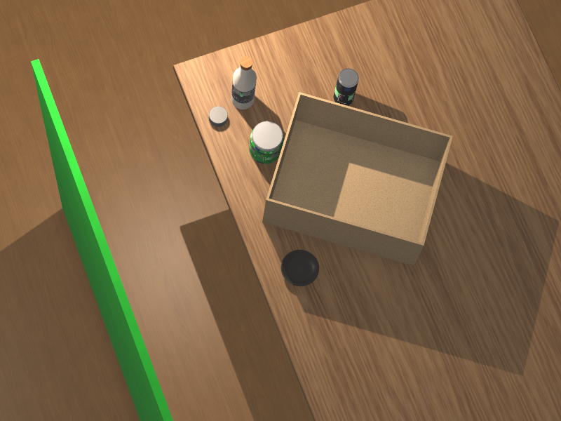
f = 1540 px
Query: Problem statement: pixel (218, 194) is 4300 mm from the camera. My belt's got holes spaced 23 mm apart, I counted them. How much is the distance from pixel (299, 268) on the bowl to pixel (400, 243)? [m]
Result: 0.24 metres.
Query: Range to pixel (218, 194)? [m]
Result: 4.3 metres.
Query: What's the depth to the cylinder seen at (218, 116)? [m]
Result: 3.56 metres.
